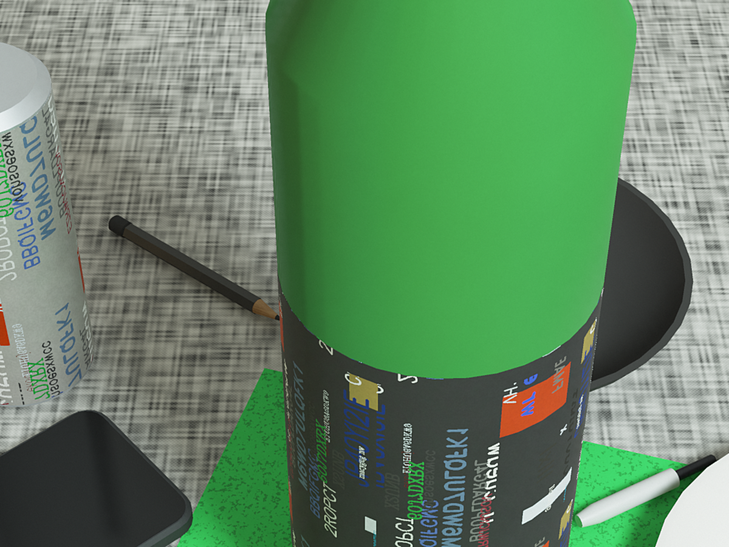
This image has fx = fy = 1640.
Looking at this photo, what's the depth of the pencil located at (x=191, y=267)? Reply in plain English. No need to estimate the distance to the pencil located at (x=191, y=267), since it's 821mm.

According to the information above, 821mm.

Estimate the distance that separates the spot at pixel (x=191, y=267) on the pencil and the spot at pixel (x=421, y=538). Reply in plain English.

293mm

